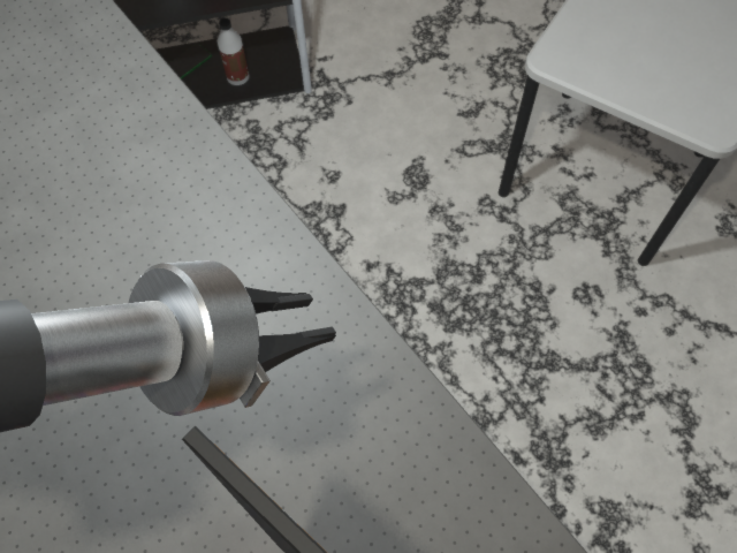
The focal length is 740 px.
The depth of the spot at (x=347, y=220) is 73 inches.
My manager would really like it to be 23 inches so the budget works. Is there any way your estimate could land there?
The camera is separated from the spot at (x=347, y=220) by 73 inches.
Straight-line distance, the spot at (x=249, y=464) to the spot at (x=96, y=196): 15.9 inches.
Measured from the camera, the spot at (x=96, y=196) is 36.8 inches away.
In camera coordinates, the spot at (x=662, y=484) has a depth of 60.8 inches.
